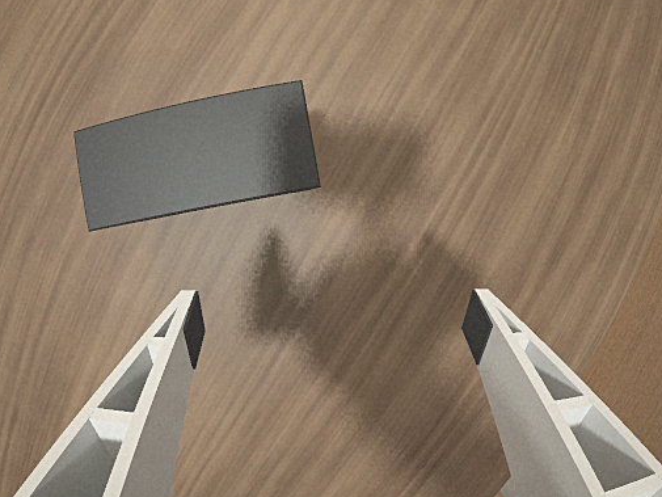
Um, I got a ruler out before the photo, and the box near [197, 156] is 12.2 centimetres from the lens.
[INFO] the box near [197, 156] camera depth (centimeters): 12.2
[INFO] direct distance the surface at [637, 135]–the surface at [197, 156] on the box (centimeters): 26.2
